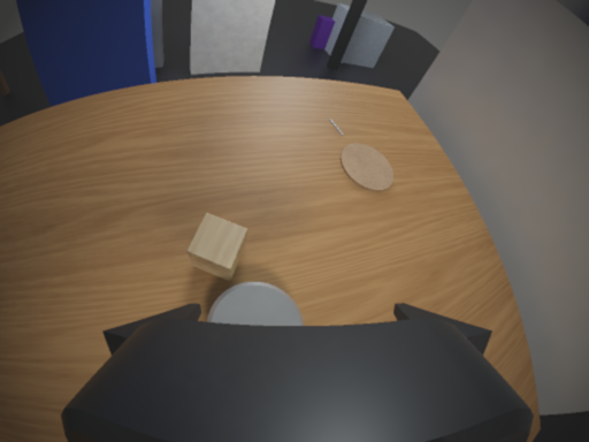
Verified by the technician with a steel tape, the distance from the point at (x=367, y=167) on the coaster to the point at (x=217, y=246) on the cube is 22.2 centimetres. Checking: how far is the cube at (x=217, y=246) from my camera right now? 19.1 centimetres
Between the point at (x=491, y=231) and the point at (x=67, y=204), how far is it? 64.8 centimetres
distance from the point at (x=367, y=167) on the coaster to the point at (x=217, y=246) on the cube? 22.2 centimetres
